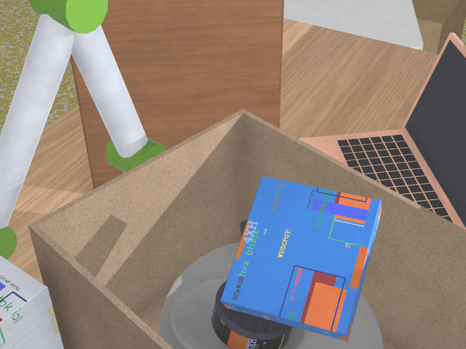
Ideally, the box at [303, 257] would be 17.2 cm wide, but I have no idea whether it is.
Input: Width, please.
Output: Around 12.5 cm across.
